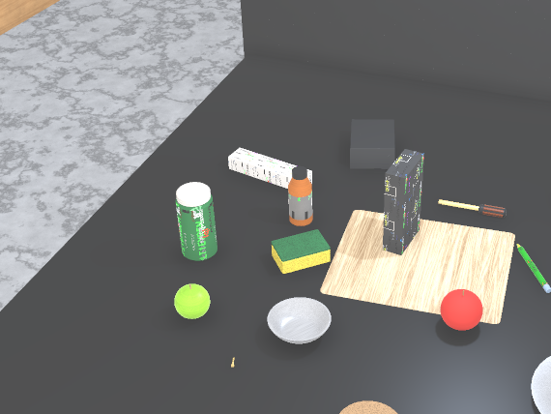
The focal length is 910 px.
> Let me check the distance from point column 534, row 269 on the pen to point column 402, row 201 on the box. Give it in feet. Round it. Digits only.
1
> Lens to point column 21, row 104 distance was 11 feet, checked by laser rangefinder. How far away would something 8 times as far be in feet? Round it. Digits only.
88
